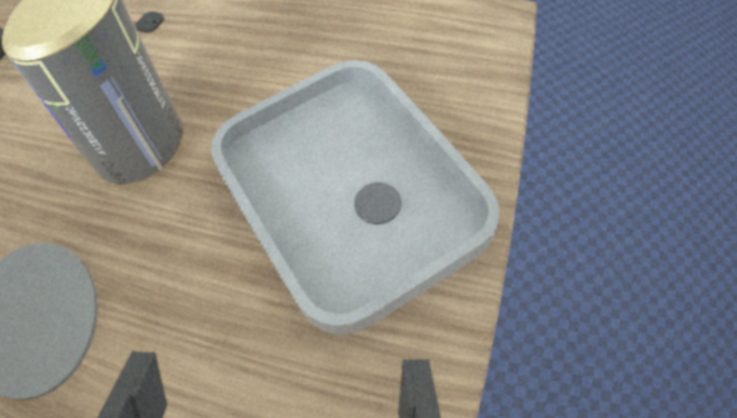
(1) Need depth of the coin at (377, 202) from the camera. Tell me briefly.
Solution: The scene depth at the coin at (377, 202) is 11.7 inches.
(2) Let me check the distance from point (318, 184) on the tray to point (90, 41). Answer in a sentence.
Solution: Measured in 3D, the distance from point (318, 184) on the tray to point (90, 41) is 5.8 inches.
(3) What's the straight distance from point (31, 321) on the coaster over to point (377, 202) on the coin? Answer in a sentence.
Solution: In the real scene, point (31, 321) on the coaster and point (377, 202) on the coin are separated by 8.4 inches, point to point.
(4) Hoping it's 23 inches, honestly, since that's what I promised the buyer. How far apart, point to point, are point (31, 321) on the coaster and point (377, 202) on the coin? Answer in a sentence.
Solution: In the real scene, point (31, 321) on the coaster and point (377, 202) on the coin are separated by 8.4 inches, point to point.
